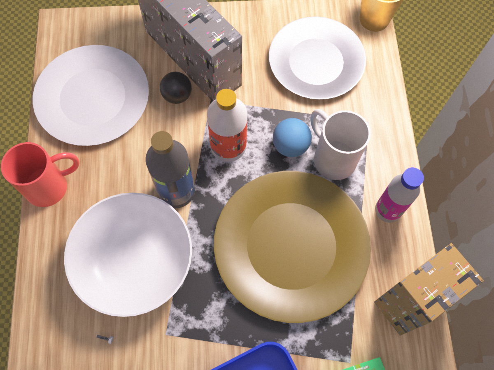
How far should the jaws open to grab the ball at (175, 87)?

Roughly 55 millimetres.

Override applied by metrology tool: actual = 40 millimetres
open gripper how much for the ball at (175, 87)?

40 millimetres

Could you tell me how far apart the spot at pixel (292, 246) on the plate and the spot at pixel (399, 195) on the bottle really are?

It comes to 141 millimetres.

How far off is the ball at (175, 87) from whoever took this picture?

717 millimetres.

